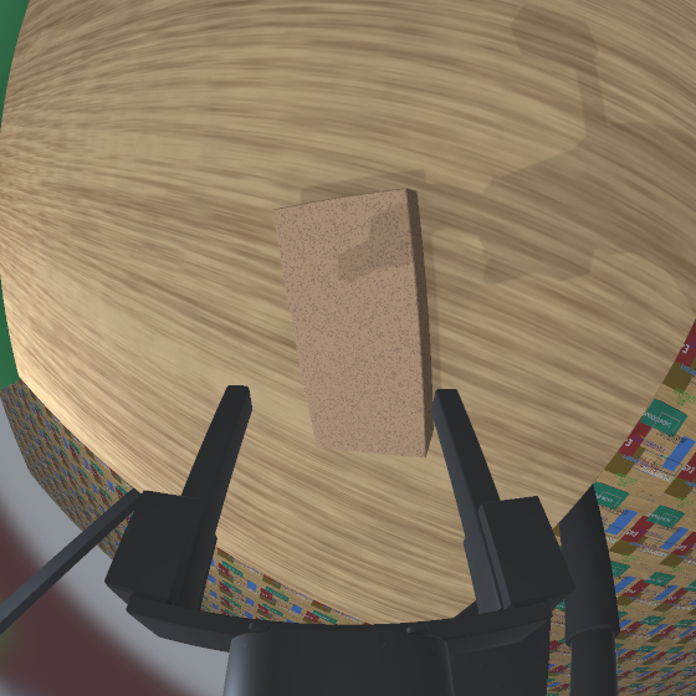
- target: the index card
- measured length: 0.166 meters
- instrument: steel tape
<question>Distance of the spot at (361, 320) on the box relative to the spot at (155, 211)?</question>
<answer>0.27 meters</answer>
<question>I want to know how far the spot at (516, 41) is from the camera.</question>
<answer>0.176 meters</answer>
